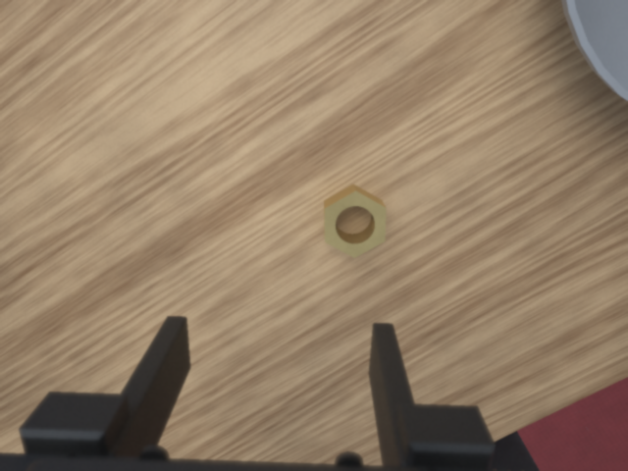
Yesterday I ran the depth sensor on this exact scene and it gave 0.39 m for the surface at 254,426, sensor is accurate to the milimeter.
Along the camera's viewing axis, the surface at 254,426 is 0.39 m out.
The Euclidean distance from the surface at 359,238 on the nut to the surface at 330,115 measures 0.086 m.
